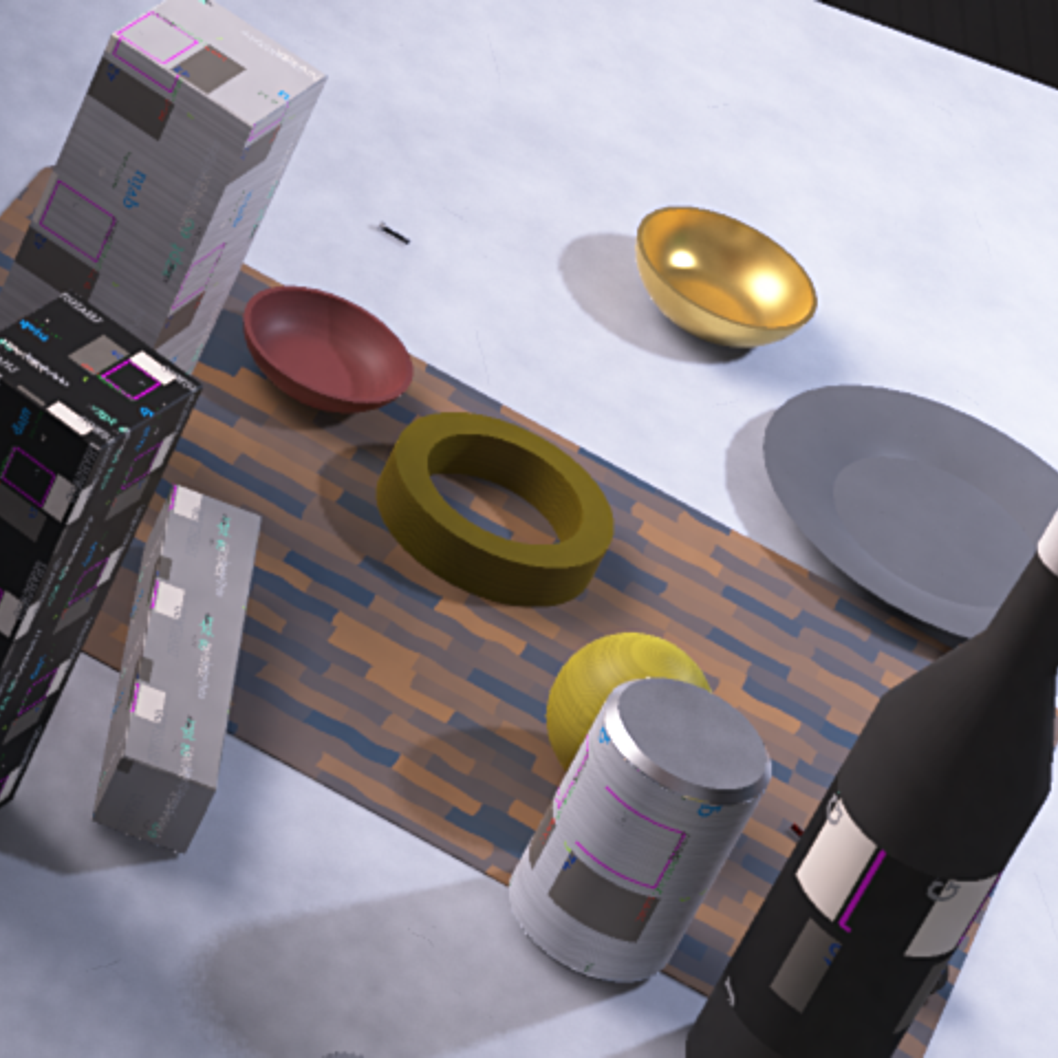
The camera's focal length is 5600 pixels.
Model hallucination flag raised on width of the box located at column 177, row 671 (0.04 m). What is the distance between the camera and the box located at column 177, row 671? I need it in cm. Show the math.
Physical size ≈ 4.5 cm
Edge pixels: (125, 658), (233, 680)
Size in pixels = √((233 − 125)² + (680 − 658)²) = 110 px
Distance = focal length × physical size / size in pixels = 5600 × 4.5 / 110 = 229.1 cm
